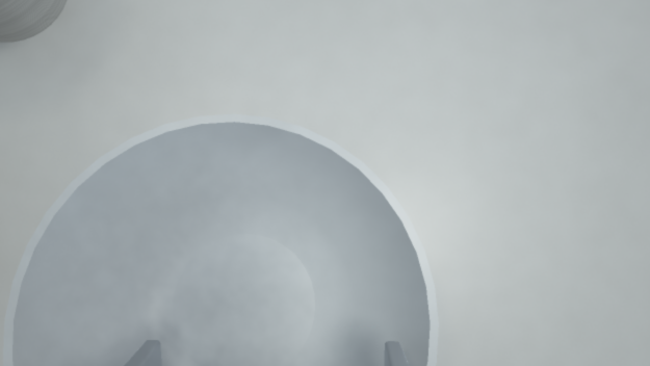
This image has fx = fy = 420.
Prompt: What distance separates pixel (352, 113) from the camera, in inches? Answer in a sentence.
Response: I'd estimate 8 inches.

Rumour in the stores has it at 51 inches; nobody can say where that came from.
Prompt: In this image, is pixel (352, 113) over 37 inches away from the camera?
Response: no

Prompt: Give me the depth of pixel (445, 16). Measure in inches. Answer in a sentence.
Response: It's 8 inches away.

